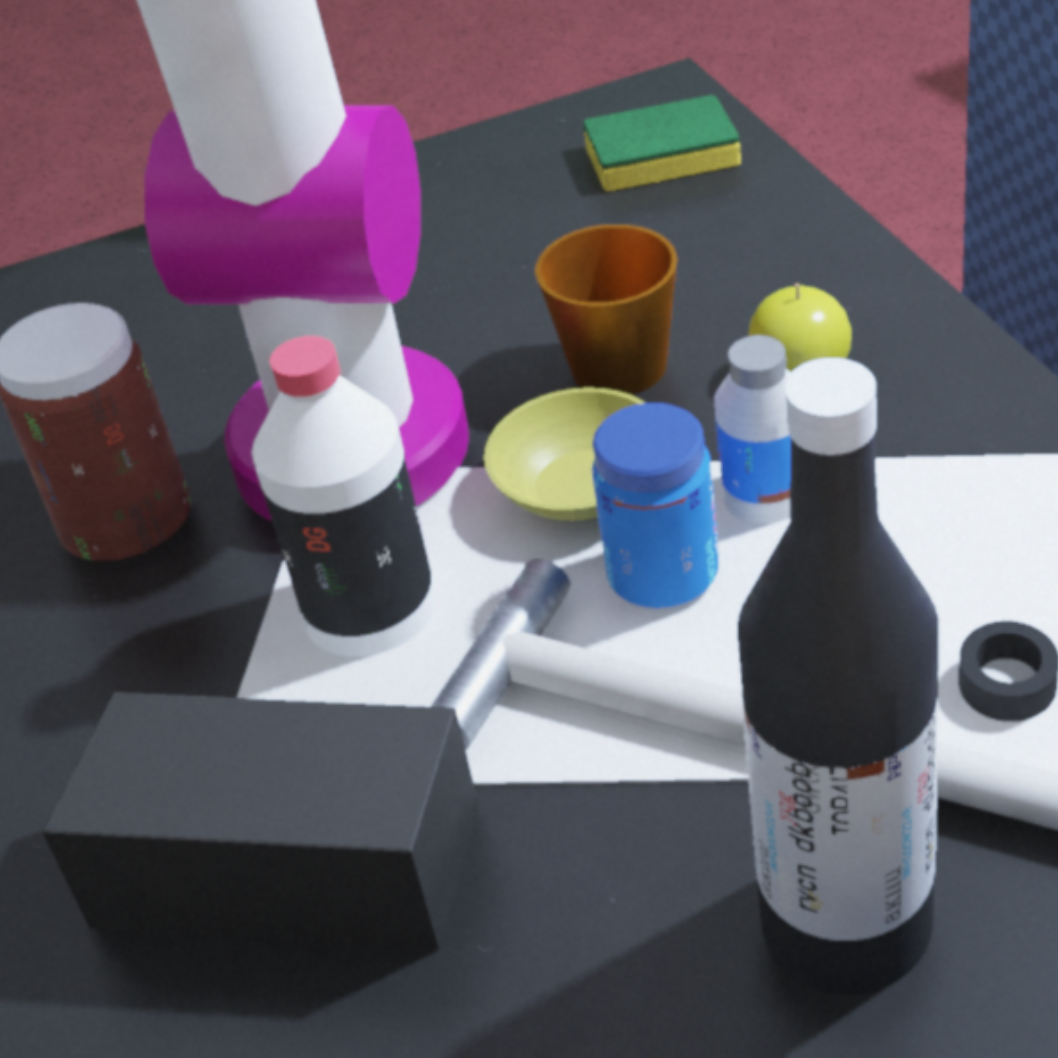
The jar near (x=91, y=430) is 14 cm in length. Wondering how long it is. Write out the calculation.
Actual span = 14.0 cm (from the question)
Answer: 14.0 cm
